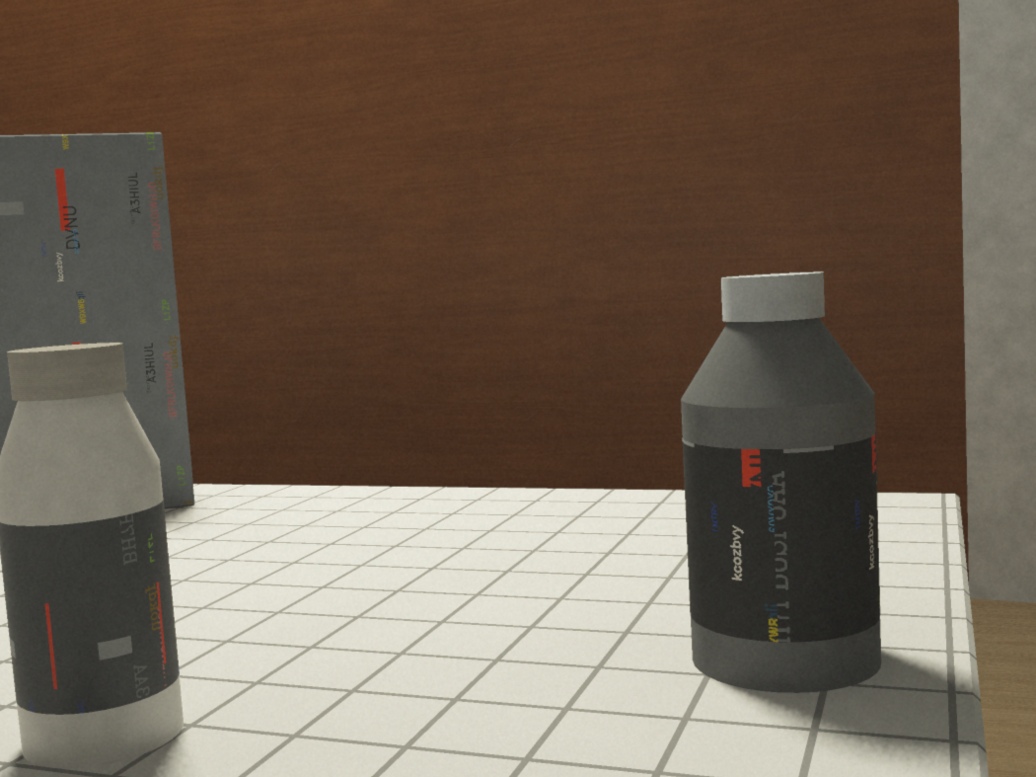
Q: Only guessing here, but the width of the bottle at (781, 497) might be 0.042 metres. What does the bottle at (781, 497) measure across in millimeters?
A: In reality, the bottle at (781, 497) is 55 millimetres wide.
